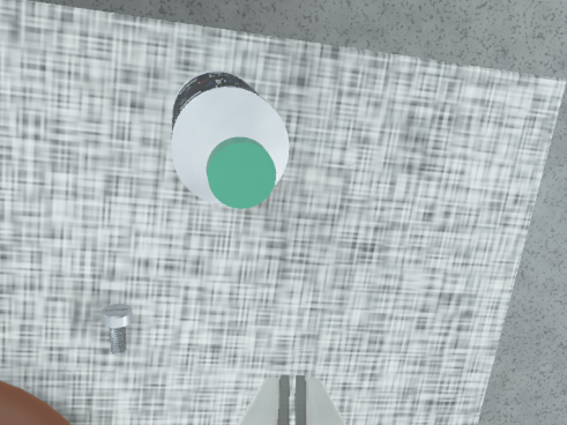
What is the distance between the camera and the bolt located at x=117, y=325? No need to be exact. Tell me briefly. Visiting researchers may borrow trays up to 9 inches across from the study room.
17 inches or so.
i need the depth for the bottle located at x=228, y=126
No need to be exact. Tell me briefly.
Its depth is about 11 inches.
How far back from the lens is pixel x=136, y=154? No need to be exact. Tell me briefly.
16 inches from the camera.
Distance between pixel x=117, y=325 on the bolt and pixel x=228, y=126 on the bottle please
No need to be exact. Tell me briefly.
Looks like 9 inches.
